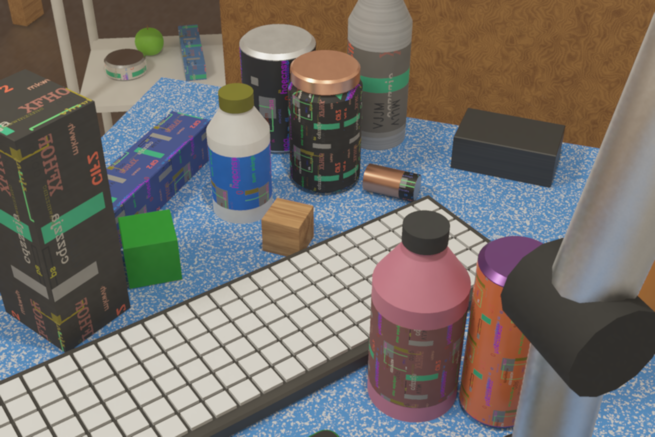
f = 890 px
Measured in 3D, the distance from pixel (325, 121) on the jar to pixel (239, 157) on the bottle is 8.5cm.
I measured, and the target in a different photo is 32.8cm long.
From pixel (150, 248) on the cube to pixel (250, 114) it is 14.3cm.
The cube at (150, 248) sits 71.5cm from the camera.
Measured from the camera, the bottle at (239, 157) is 76.3cm away.
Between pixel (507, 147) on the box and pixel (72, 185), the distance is 41.8cm.
